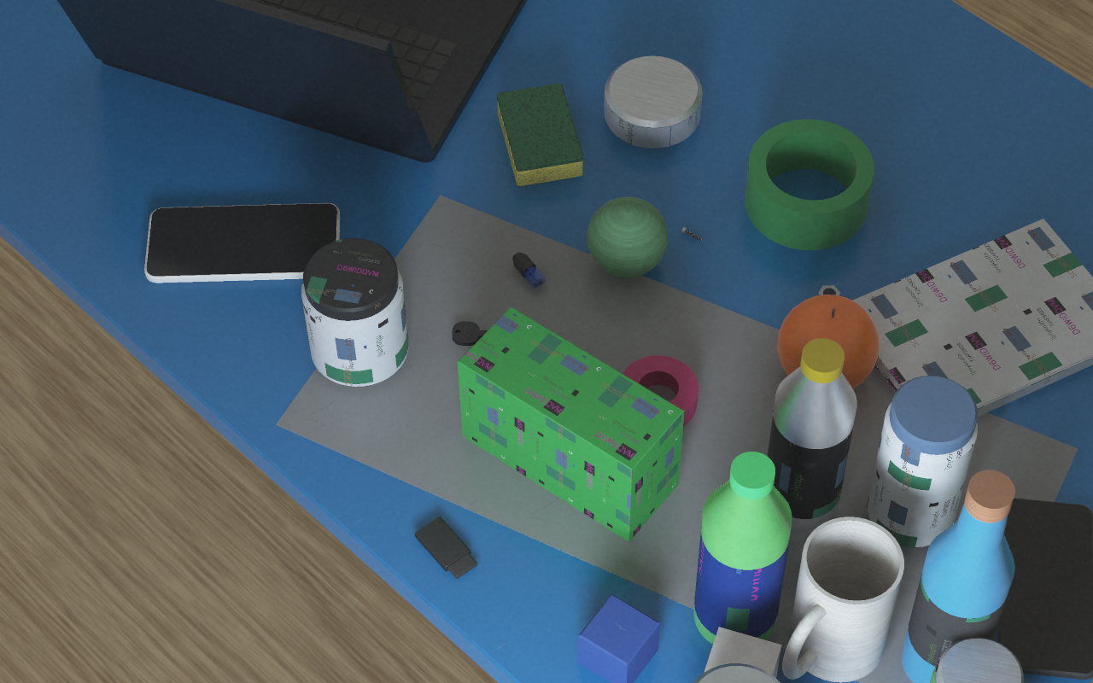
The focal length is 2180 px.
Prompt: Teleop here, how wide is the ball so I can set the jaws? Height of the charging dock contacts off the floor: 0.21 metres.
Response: 0.06 metres

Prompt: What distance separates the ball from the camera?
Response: 1.76 metres

